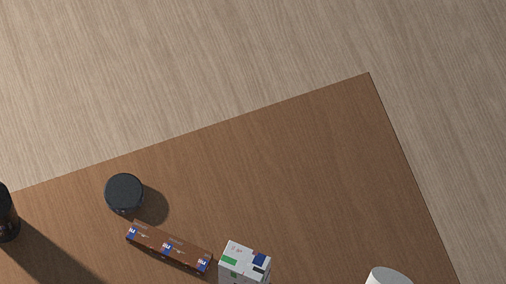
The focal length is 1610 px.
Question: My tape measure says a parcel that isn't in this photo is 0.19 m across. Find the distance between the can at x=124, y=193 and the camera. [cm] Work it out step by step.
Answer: Physical size ~ 8.5 cm
Edges: (103, 193), (143, 193)
Size in the image = 143 - 103 = 40 px
Depth = focal length * physical size / size in the image = 1610 * 8.5 / 40 = 342.1 cm
